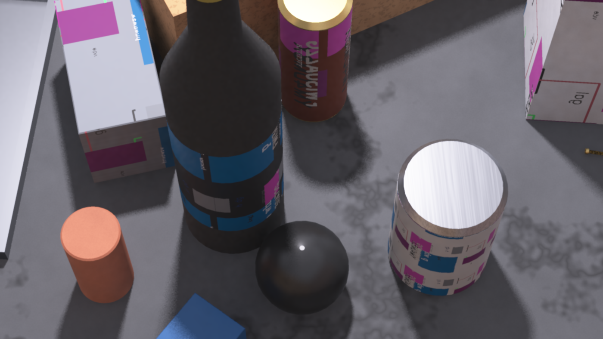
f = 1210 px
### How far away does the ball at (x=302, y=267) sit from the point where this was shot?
~82.9 cm.

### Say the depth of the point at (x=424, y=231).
~80 cm.

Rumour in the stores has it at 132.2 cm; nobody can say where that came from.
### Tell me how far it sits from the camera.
~80 cm.

